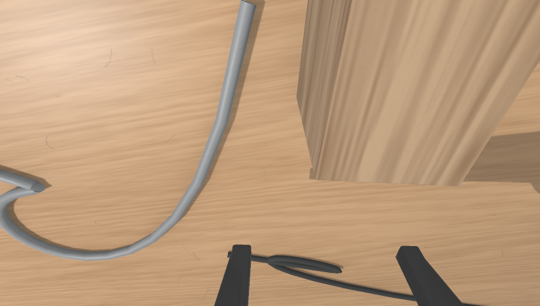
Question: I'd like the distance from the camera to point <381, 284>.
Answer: about 21.7 cm

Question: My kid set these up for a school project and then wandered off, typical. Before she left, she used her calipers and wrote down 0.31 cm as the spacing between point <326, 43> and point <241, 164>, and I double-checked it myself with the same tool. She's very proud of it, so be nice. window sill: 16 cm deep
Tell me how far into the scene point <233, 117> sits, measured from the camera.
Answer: about 12.7 cm

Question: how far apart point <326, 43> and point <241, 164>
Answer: 0.31 cm can't be right. It looks like about 9.4 cm.

